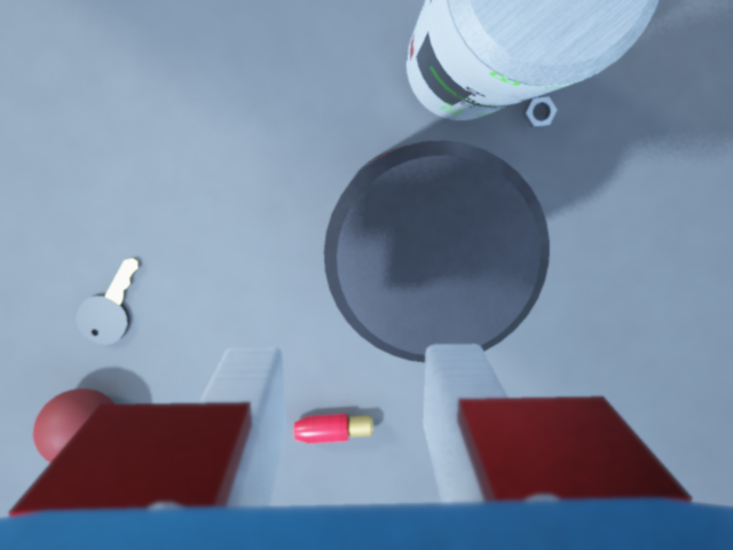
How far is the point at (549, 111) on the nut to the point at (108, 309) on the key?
0.245 m
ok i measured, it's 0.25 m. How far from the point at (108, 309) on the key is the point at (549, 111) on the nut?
0.25 m
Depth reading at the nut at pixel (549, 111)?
0.258 m
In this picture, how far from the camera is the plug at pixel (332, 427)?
0.285 m
